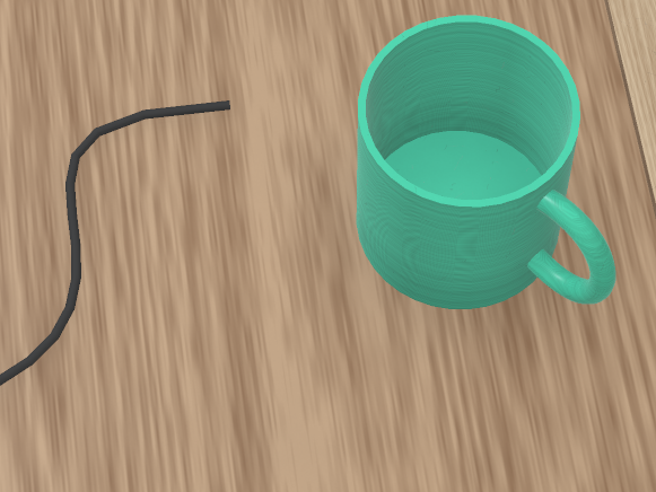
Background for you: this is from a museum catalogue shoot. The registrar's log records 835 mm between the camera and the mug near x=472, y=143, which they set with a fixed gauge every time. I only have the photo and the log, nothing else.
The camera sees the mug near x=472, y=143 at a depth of 835 mm.
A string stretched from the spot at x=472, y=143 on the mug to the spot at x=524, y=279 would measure 62 mm.
